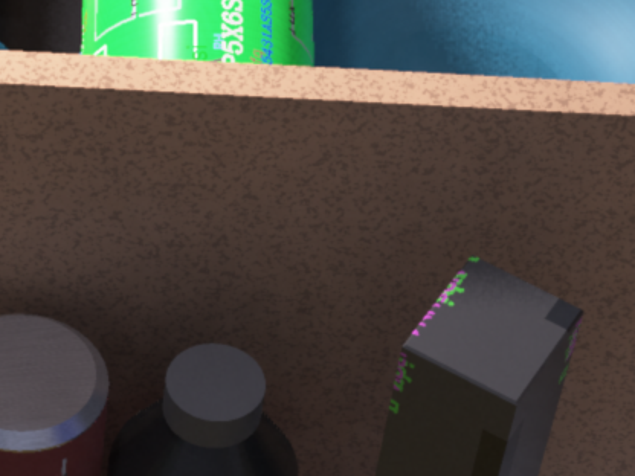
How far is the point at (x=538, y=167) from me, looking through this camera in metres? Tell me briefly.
Roughly 0.881 m from the viewpoint.
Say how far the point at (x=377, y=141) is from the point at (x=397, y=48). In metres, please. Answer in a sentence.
They're about 0.231 m apart.
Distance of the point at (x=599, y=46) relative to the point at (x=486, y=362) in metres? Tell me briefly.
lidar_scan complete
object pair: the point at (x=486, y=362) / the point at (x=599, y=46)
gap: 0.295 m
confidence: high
Based on your figure, 0.295 m.
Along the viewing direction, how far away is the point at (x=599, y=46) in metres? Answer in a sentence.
That's 1.11 m.
